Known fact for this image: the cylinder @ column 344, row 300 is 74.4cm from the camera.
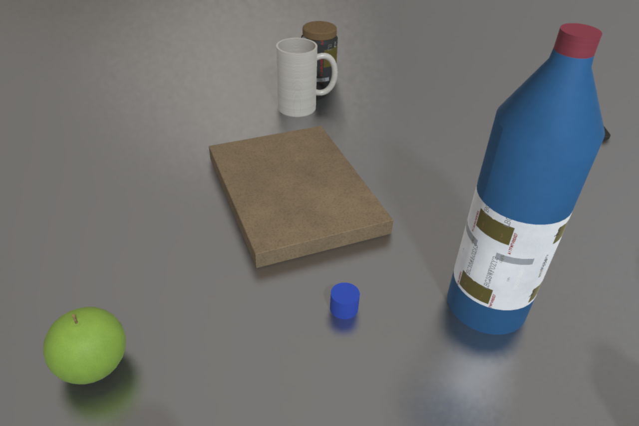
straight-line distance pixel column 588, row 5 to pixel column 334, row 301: 167.9cm
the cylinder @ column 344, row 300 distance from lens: 74.4cm
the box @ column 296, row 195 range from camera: 92.7cm
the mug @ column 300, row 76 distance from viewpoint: 113.8cm
